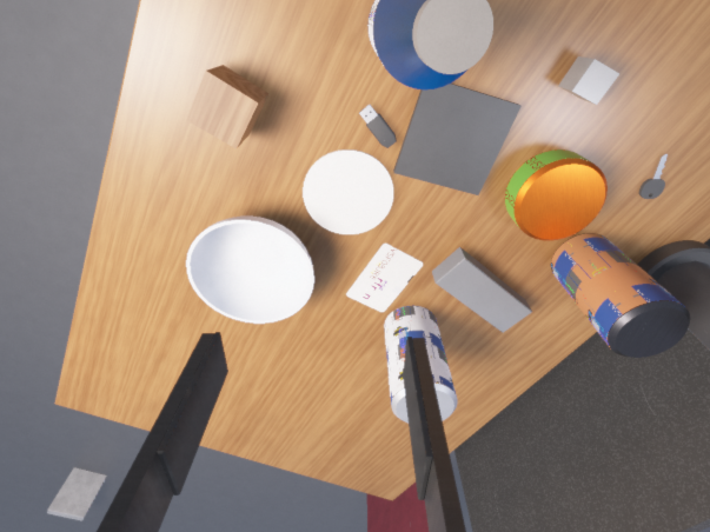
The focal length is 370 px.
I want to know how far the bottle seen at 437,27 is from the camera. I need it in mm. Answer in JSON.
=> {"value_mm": 142}
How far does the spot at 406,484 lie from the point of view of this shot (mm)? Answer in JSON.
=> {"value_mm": 702}
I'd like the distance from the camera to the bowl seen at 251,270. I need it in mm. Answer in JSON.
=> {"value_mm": 430}
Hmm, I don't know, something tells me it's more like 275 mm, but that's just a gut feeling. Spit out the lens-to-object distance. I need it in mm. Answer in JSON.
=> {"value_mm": 430}
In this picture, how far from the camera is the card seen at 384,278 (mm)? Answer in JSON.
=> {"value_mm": 440}
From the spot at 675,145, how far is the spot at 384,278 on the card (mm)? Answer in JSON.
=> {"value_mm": 314}
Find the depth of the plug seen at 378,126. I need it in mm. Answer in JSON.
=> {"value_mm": 336}
